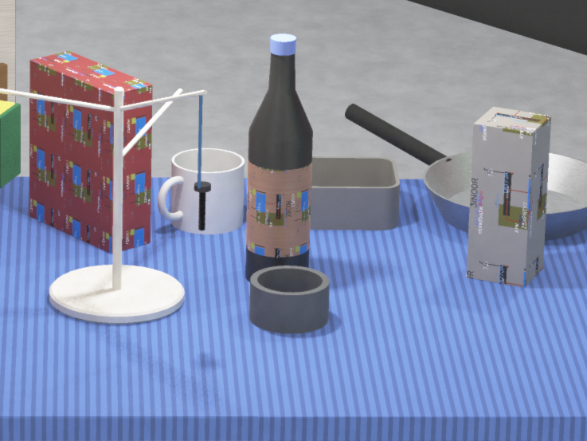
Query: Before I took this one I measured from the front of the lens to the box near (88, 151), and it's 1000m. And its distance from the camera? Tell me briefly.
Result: That 1000m doesn't fit this picture. I'd estimate 4.36m.
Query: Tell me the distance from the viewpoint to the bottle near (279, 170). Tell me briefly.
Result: The depth is 4.23m.
